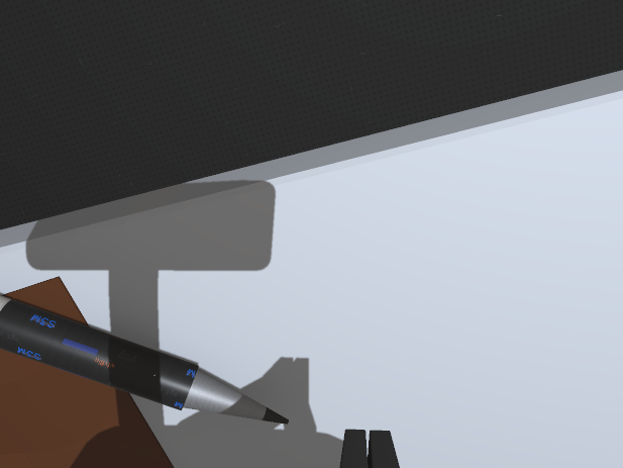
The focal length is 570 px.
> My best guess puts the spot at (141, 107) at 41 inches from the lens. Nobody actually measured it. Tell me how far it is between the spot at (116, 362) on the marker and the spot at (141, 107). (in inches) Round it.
~26 inches
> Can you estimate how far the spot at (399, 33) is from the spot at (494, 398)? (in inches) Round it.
~24 inches
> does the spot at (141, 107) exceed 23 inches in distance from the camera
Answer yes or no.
Yes
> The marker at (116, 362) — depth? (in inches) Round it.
~8 inches
